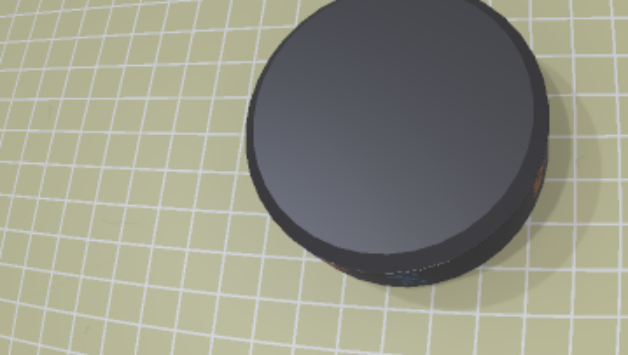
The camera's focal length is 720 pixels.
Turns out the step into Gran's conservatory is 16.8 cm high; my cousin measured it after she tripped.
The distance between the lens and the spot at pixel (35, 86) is 27.6 cm.
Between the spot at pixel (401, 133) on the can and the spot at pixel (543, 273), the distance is 6 cm.
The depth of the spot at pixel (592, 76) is 21 cm.
